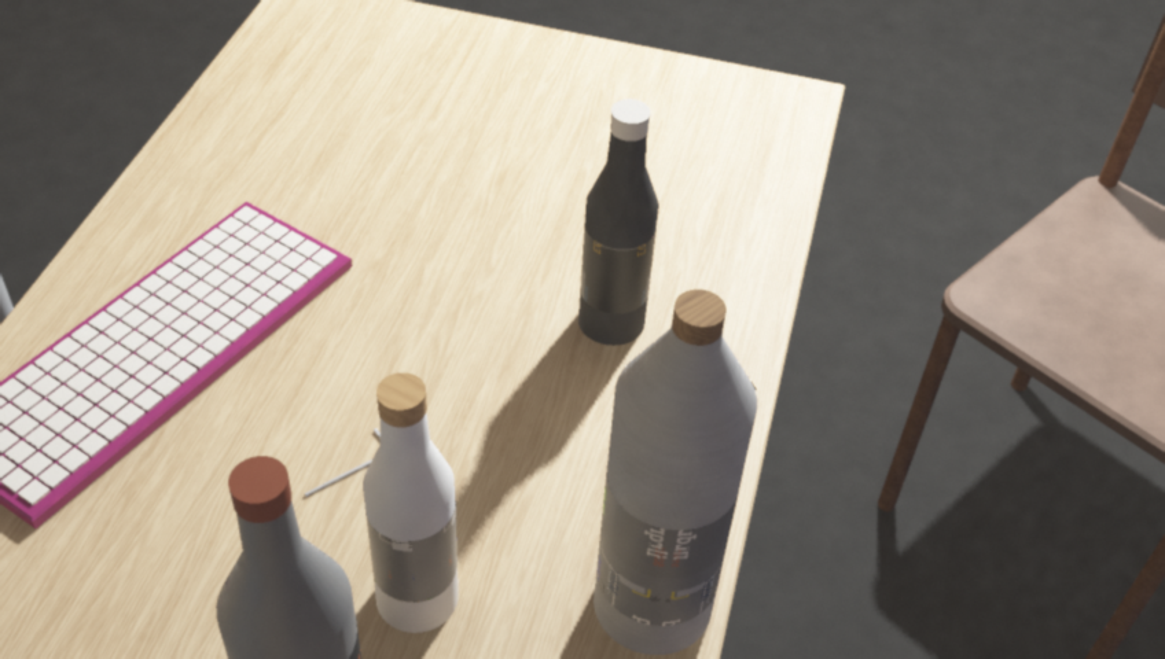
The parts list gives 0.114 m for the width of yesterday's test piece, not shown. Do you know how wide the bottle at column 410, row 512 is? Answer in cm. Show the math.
Distance ≈ 85.8 cm
Endpoints: (365, 504), (454, 500)
Size in the image = √((454 − 365)² + (504 − 500)²) = 89 px
Focal length ≈ 1320 px
Physical size = distance × size in the image / focal length = 85.8 × 89 / 1320 = 5.8 cm
